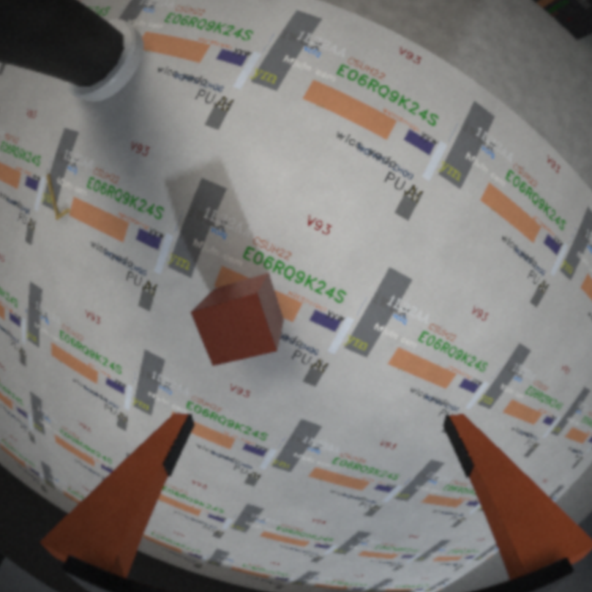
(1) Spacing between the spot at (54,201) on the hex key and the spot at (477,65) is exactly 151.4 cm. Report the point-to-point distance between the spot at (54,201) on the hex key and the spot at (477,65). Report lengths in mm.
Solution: 1514 mm
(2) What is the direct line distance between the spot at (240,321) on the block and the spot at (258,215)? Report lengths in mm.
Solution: 97 mm
